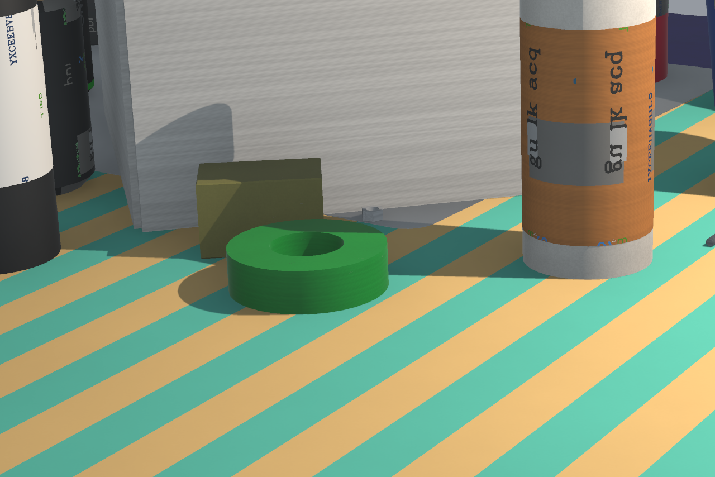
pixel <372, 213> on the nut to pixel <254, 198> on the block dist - 7cm
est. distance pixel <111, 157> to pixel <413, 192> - 19cm
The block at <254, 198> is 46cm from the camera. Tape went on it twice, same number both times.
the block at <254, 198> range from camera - 46cm
